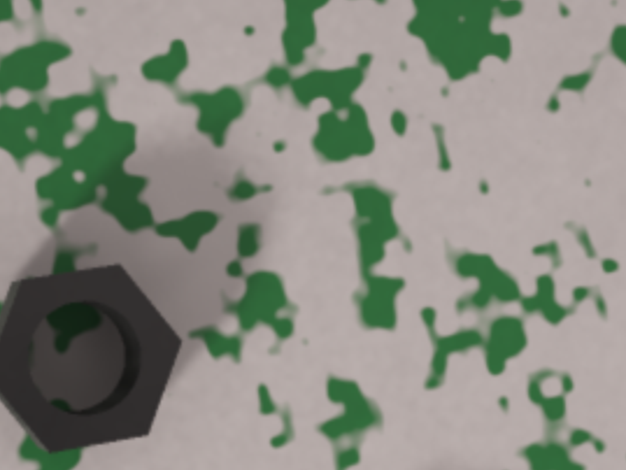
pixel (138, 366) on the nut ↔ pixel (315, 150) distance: 4.7 cm
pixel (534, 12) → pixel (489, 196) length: 3.1 cm
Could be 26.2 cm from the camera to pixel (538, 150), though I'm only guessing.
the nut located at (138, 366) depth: 25.3 cm
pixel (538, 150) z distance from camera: 28.5 cm
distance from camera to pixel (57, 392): 26.1 cm
